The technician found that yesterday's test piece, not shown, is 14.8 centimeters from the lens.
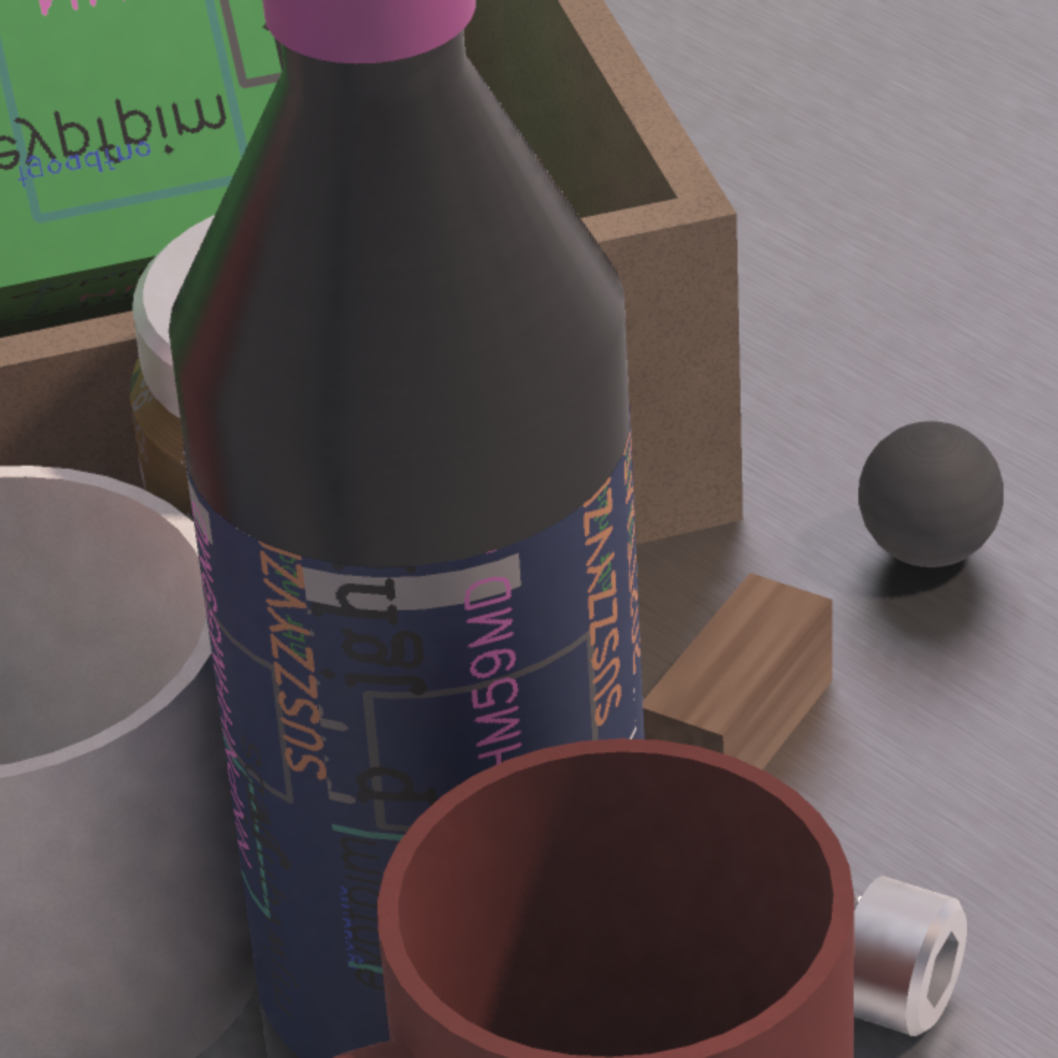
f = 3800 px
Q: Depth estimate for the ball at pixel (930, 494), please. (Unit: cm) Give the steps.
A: True size ≈ 2.8 cm
Opposite edges: (858, 494), (1002, 494)
Size in the image = 1002 − 858 = 144 px
Depth = focal length × true size / size in the image = 3800 × 2.8 / 144 = 73.9 cm
